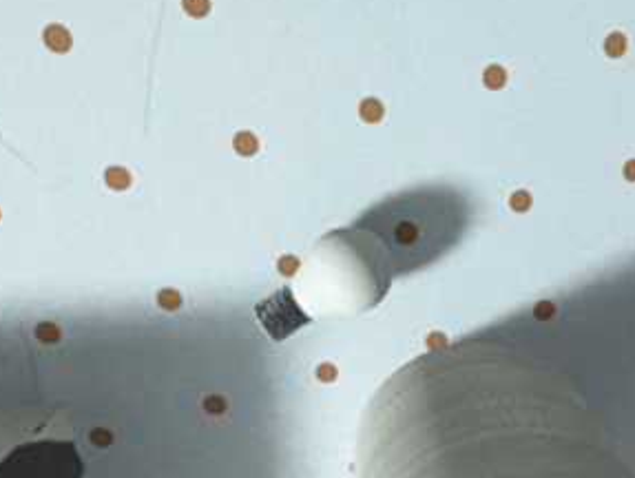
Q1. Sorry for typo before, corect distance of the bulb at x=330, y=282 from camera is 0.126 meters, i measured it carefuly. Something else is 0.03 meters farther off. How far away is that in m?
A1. 0.156 meters

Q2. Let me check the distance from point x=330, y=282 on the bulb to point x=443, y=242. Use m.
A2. 0.028 meters

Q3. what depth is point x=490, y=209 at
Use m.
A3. 0.138 meters

